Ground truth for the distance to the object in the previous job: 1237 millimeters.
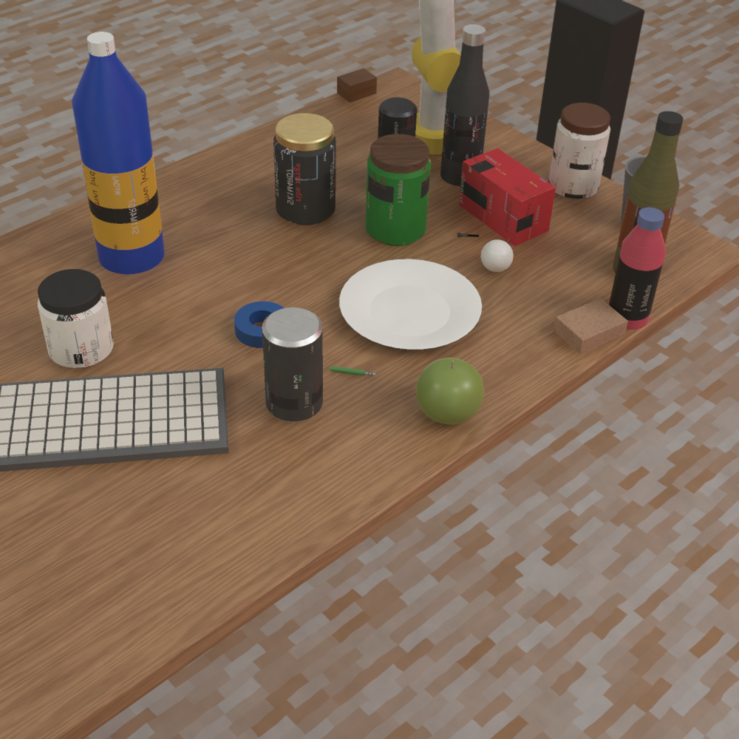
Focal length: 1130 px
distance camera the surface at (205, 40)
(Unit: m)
3.71 metres.
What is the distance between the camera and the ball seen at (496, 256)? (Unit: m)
Approximately 1.47 metres.
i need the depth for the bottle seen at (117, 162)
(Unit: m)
It's roughly 1.37 metres from the lens.
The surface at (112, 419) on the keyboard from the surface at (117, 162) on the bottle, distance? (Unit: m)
approx 0.33 metres
